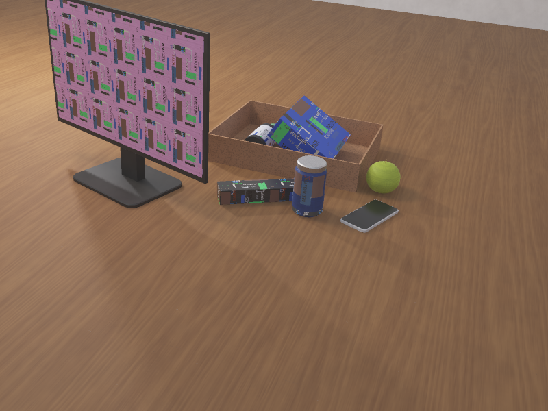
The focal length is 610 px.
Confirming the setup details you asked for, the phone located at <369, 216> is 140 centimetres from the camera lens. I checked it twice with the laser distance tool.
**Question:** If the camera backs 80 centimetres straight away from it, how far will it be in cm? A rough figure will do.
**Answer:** That would be 220 centimetres.

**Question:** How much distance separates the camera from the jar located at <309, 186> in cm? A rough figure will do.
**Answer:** It's 135 centimetres away.

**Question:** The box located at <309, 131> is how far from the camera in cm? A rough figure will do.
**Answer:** 158 centimetres.

